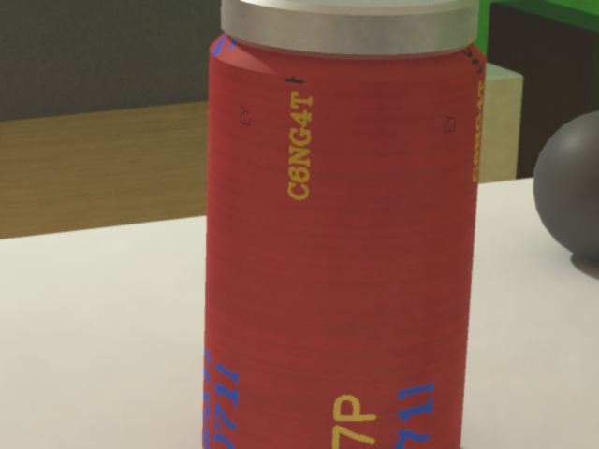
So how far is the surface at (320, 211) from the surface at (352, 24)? around 54 mm
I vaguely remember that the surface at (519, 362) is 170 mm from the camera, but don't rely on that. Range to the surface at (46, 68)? around 4182 mm
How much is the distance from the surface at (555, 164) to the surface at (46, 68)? around 3542 mm
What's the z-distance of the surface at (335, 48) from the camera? around 472 mm
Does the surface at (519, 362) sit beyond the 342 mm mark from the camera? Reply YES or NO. YES
